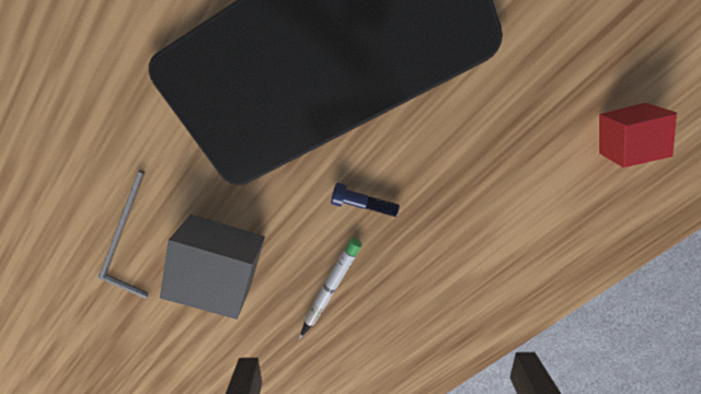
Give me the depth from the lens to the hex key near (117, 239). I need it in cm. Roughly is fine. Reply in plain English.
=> I'd say 22 cm.
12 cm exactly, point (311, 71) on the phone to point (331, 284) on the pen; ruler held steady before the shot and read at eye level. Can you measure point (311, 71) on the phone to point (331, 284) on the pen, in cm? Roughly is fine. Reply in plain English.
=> I get 12 cm.
